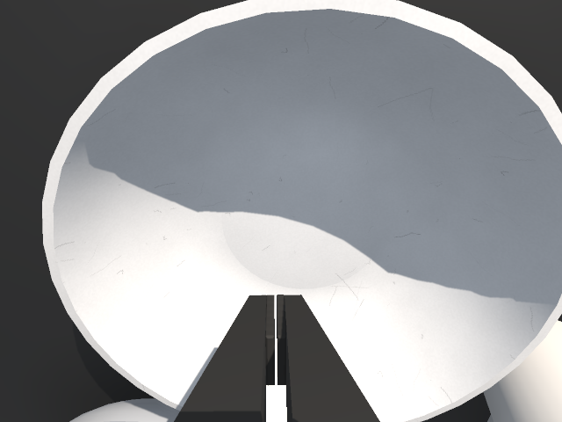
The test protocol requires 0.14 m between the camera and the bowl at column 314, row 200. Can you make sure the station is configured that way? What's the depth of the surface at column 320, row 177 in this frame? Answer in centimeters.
13.3 centimeters

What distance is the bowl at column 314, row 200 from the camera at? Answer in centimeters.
13.8 centimeters

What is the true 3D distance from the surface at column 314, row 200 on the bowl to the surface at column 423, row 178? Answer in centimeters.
3.9 centimeters

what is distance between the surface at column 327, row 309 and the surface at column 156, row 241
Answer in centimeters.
7.9 centimeters

